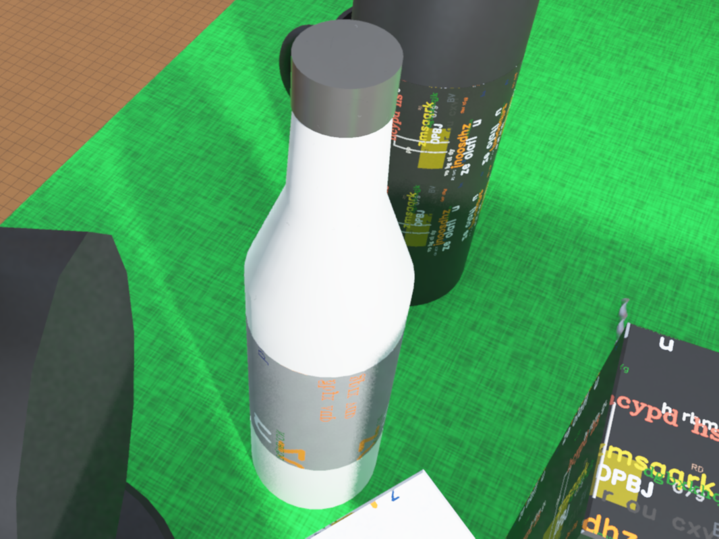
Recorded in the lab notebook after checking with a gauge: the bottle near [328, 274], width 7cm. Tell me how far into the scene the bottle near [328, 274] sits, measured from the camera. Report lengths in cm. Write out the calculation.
True size = 7.0 cm (your figure)
Endpoints: (245, 267), (411, 261)
Apparent size = √((411 − 245)² + (267 − 261)²) = 166 px
Focal length ≈ 850 px
Depth = focal length × true size ÷ apparent size = 850 × 7.0 ÷ 166 = 35.8 cm
